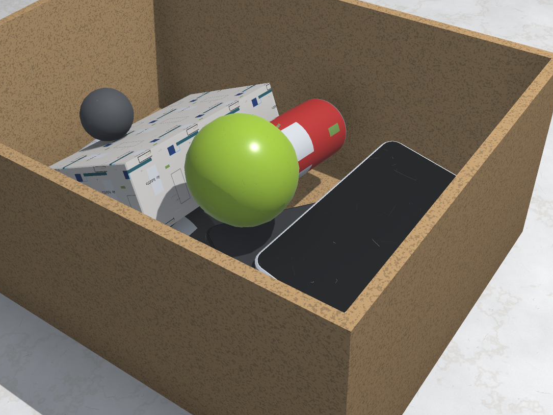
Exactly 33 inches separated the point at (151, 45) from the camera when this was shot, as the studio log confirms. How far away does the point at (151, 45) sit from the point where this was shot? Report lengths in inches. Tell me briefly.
The point at (151, 45) is at a depth of 33 inches.
